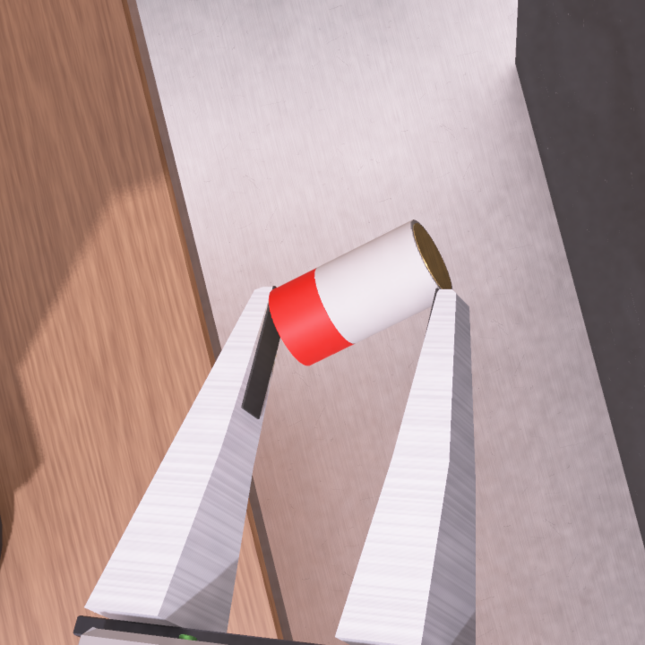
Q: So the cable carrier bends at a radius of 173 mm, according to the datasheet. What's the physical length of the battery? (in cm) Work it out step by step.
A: Depth ≈ 50.2 cm
Endpoints: (280, 334), (440, 253)
Size in the image = √((440 - 280)² + (334 - 253)²) = 179 px
Focal length ≈ 1670 px
Actual size = depth × size in the image / focal length = 50.2 × 179 / 1670 = 5.4 cm
